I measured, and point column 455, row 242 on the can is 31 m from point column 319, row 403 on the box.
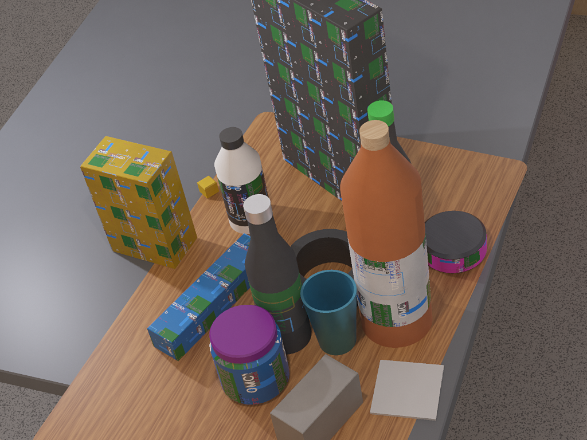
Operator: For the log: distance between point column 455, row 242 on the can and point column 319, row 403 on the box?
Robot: About 0.3 m, going by the photo. Is 31 m a typo?
